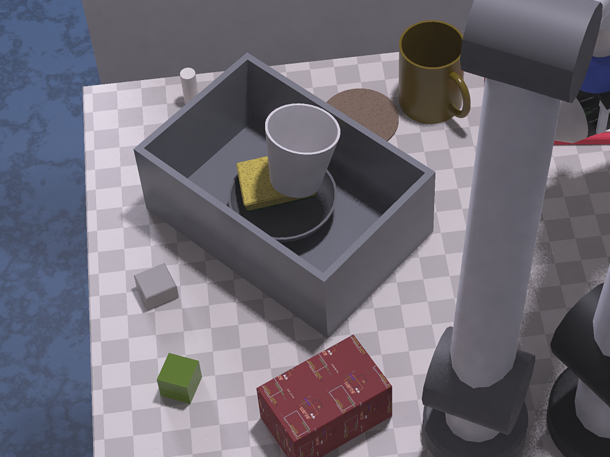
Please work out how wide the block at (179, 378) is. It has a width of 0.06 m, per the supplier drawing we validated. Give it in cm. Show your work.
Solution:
True span: about 6.0 cm (as stated)
There's nothing to calculate: the width is 6.0 cm.
